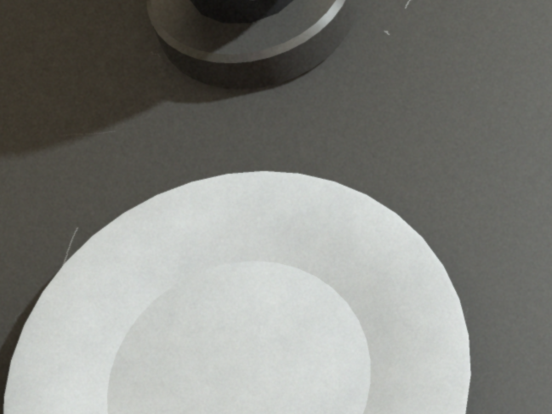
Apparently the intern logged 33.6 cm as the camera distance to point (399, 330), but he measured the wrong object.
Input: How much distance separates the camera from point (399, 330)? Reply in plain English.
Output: That's 64.3 cm.
